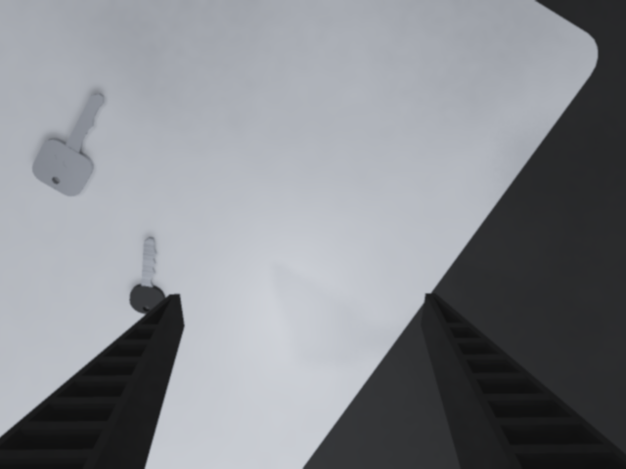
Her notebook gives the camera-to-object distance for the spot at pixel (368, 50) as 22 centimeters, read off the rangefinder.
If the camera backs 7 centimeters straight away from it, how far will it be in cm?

29

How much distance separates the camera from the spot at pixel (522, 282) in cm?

28

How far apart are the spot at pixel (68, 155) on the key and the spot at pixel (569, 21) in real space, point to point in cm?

24.3

